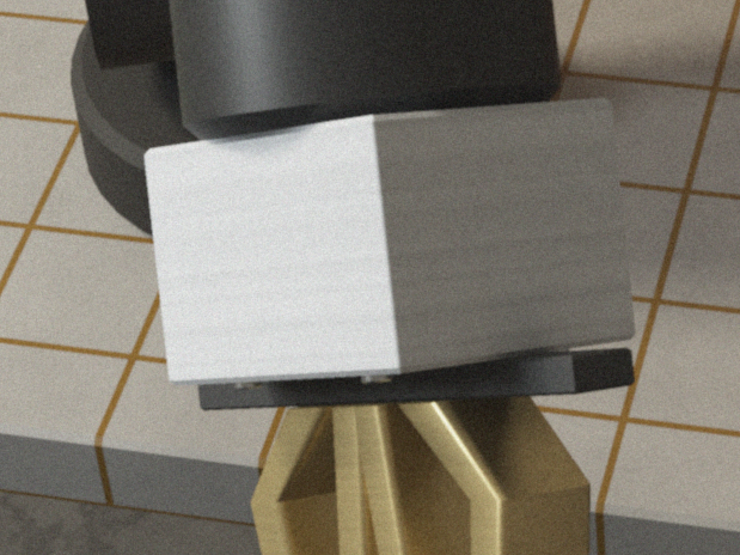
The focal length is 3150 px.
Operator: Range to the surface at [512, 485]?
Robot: 49.5 centimetres
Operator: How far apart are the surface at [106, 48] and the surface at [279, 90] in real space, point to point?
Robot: 41 centimetres
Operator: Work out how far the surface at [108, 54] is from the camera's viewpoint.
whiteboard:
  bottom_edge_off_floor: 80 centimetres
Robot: 90.3 centimetres
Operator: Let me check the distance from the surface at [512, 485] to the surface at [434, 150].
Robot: 5.4 centimetres
